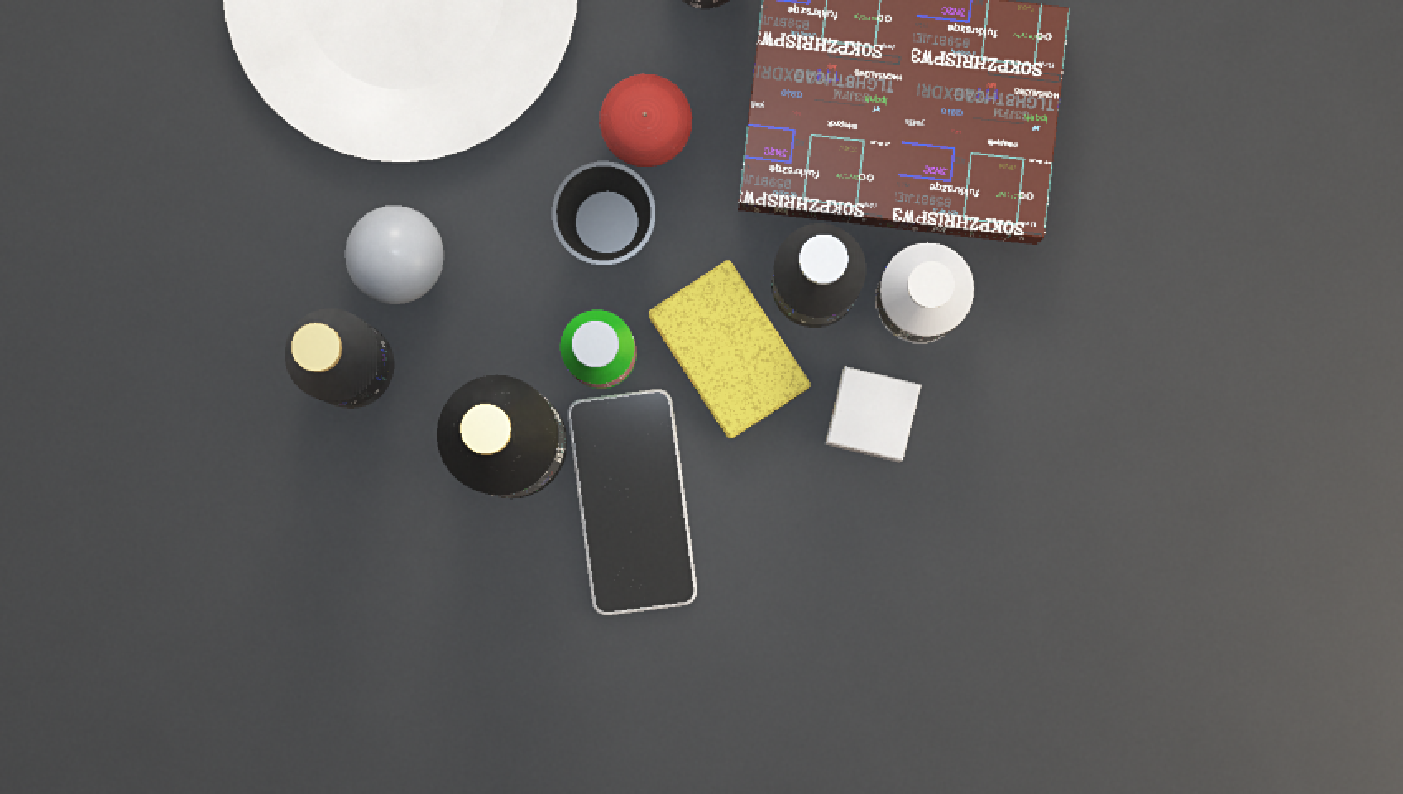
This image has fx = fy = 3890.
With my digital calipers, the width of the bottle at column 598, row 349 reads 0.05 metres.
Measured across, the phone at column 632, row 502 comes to 0.07 metres.
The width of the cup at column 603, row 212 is 0.06 metres.
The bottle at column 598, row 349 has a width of 0.05 metres.
